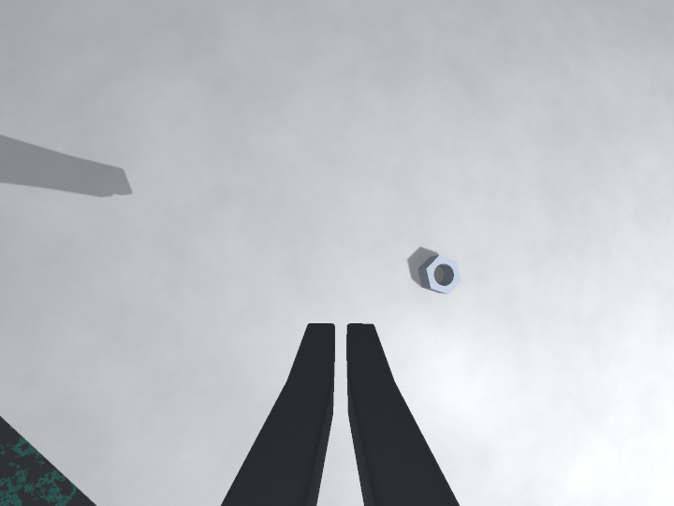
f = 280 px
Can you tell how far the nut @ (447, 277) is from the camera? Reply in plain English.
The nut @ (447, 277) is at a depth of 0.216 meters.
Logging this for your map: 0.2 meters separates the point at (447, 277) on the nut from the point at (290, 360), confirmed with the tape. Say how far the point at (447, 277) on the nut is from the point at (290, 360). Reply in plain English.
The Euclidean distance from the point at (447, 277) on the nut to the point at (290, 360) measures 0.2 meters.
